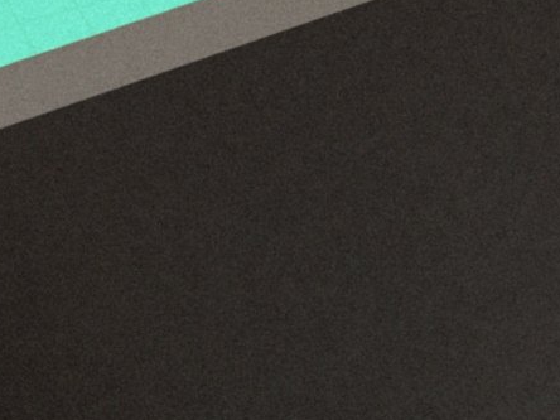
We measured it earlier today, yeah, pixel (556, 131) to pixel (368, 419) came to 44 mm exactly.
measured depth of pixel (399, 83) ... 275 mm.
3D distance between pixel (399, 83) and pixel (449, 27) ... 8 mm.
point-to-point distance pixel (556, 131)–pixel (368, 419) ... 44 mm.
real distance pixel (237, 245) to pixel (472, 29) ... 35 mm.
